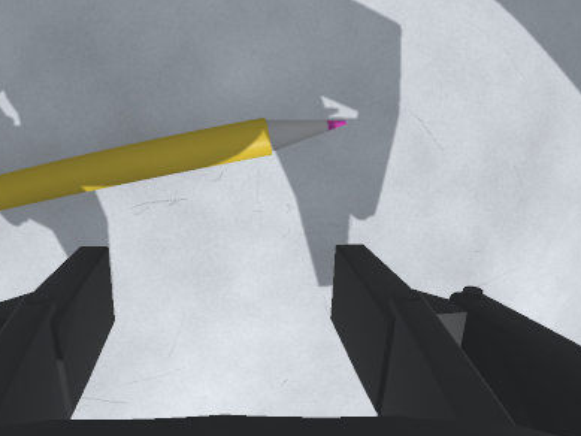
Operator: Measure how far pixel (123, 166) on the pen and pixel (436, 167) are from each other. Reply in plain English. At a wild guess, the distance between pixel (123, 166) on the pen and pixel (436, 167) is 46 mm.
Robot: Around 95 mm.
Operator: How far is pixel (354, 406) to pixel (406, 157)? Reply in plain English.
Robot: roughly 91 mm
